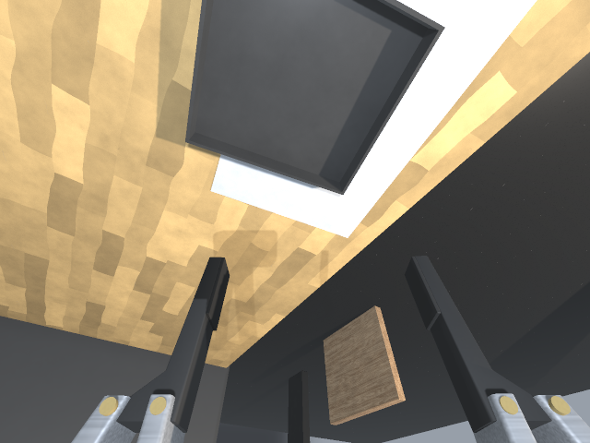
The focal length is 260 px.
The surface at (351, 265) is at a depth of 155.8 cm.
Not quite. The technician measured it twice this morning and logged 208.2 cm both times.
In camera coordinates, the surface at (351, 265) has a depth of 208.2 cm.
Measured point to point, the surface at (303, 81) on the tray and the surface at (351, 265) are 177.4 cm apart.
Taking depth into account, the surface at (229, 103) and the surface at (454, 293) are 255.3 cm apart.
